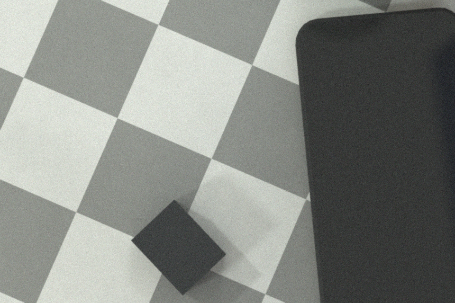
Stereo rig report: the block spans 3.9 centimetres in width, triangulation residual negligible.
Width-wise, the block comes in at 3.9 centimetres.
